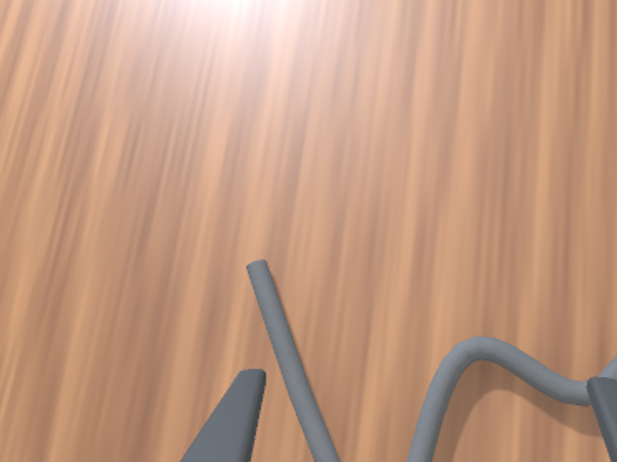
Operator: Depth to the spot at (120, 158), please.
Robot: 22.8 cm
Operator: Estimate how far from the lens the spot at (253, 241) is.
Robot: 20.8 cm
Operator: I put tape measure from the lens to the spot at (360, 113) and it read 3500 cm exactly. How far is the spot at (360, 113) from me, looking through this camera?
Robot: I think there's been a mix-up: it looks like 21.3 cm, not 3500 cm.
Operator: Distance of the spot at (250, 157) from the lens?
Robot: 21.7 cm
